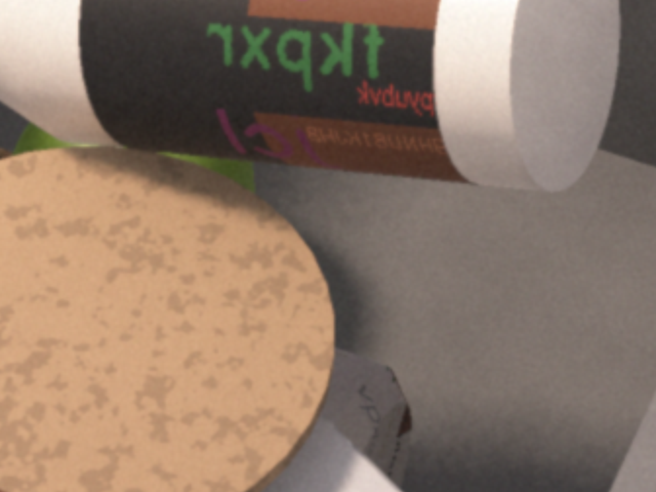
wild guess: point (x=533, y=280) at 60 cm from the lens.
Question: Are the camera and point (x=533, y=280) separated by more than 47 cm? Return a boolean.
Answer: true

